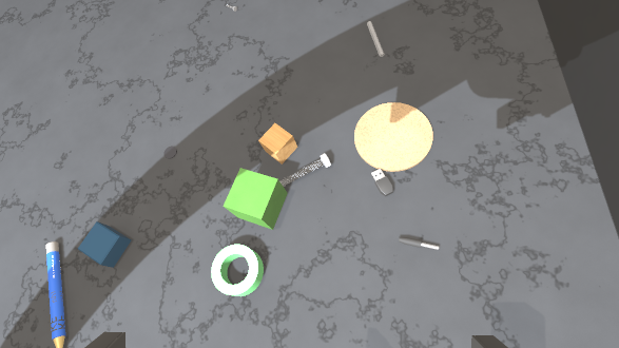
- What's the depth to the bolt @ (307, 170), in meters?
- The camera sees the bolt @ (307, 170) at a depth of 0.428m.
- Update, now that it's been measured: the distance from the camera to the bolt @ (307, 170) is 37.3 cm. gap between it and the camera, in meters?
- The bolt @ (307, 170) is at a depth of 0.373m.
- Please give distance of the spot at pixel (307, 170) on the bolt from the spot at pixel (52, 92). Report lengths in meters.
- The segment joining the spot at pixel (307, 170) on the bolt and the spot at pixel (52, 92) has a length of 0.394m.
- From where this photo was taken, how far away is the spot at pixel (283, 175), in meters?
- The camera is separated from the spot at pixel (283, 175) by 0.386m.
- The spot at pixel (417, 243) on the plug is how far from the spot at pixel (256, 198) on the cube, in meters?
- The vector from the spot at pixel (256, 198) on the cube to the spot at pixel (417, 243) on the plug has a length of 0.151m.
